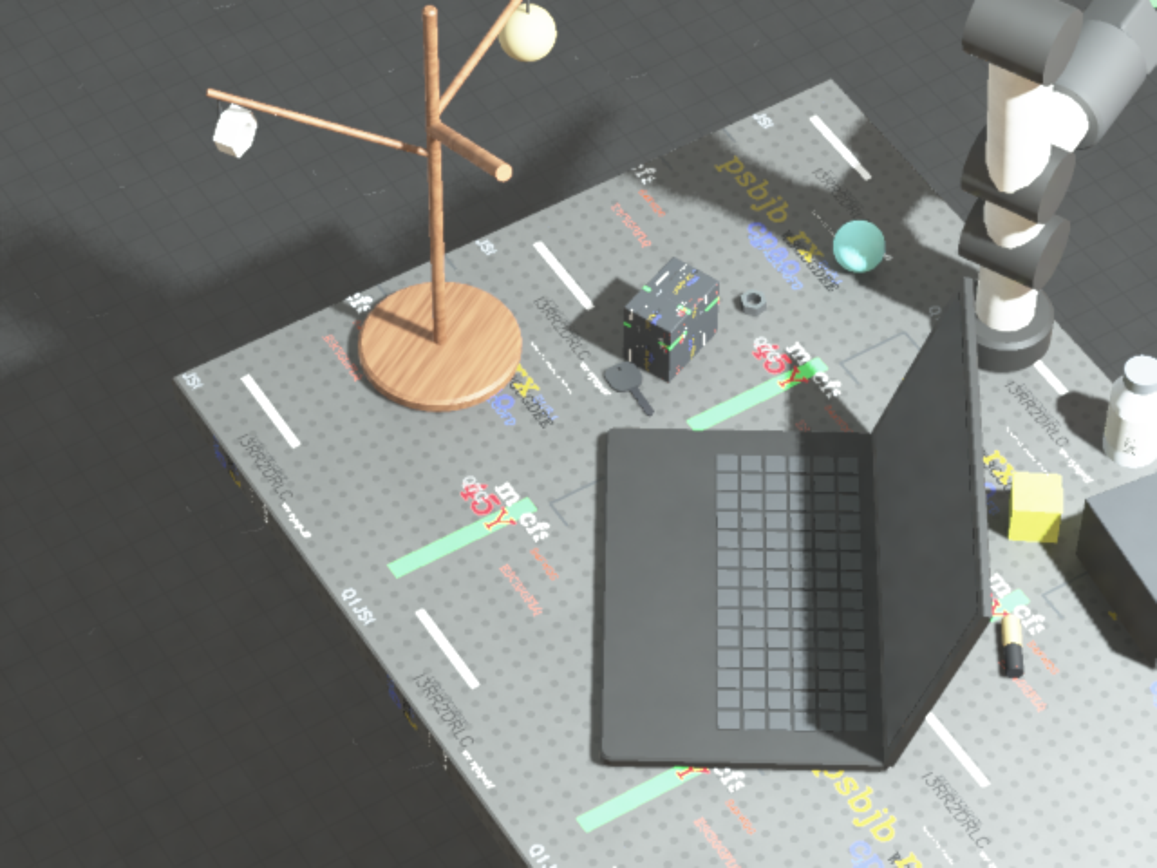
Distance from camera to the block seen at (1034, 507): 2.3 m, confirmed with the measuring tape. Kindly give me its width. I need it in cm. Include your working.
Distance from the camera = 230.0 cm (given)
Endpoints: (1009, 507), (1060, 507)
Apparent size = 1060 - 1009 = 51 px
Focal length ~ 3920 px
Physical size = distance from the camera * apparent size / focal length = 230.0 * 51 / 3920 = 3.0 cm
